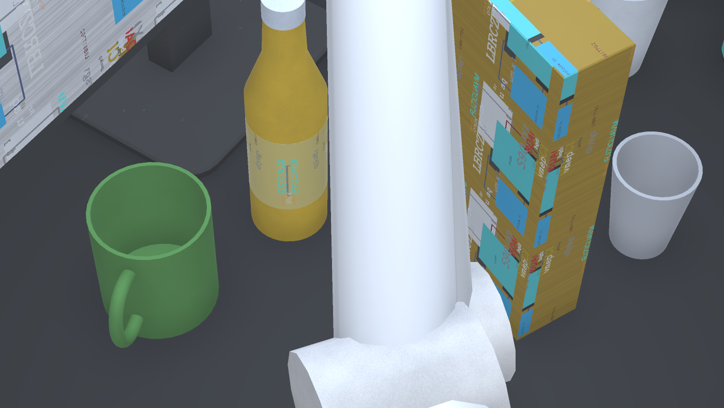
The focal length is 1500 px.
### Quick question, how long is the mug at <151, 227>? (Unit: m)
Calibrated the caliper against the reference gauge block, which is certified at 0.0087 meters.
0.13 m

